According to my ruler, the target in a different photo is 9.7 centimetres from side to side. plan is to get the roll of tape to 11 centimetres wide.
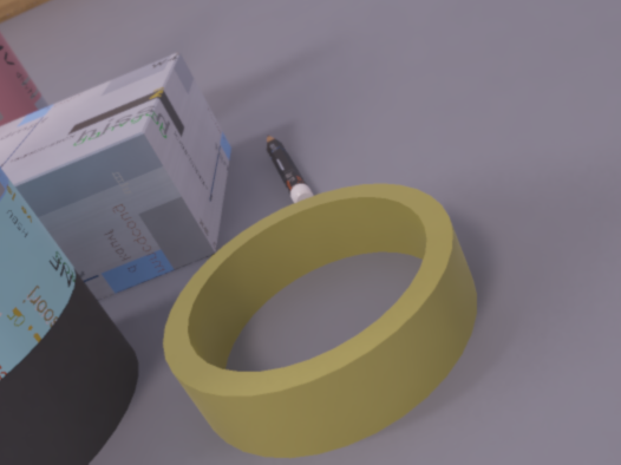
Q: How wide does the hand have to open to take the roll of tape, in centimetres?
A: ~8.2 centimetres
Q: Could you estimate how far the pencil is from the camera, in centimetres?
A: ~31 centimetres
